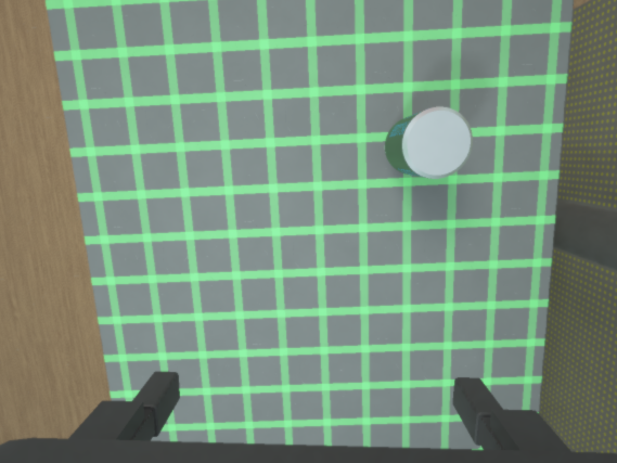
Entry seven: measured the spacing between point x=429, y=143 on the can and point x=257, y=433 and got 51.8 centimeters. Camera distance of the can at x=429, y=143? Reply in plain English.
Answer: The range from the camera to the can at x=429, y=143 is 45.3 centimeters.
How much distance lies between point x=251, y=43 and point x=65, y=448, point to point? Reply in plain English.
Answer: Between point x=251, y=43 and point x=65, y=448, the distance is 54.5 centimeters.
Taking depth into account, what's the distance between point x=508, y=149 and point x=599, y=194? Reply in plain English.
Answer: The Euclidean distance from point x=508, y=149 to point x=599, y=194 measures 57.7 centimeters.
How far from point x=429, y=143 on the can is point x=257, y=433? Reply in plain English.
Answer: Going straight from point x=429, y=143 on the can to point x=257, y=433 covers 51.8 centimeters.
